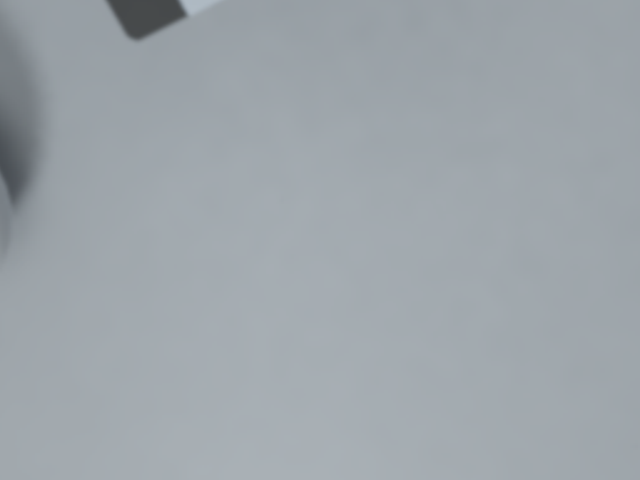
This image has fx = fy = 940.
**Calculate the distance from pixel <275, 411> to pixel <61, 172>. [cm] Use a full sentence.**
From pixel <275, 411> to pixel <61, 172> it is 9.5 cm.

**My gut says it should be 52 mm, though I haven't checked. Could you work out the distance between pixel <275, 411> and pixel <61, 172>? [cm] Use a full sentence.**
As the crow flies, pixel <275, 411> to pixel <61, 172> is 9.5 cm.

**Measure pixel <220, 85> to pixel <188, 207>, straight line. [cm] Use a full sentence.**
As the crow flies, pixel <220, 85> to pixel <188, 207> is 3.6 cm.

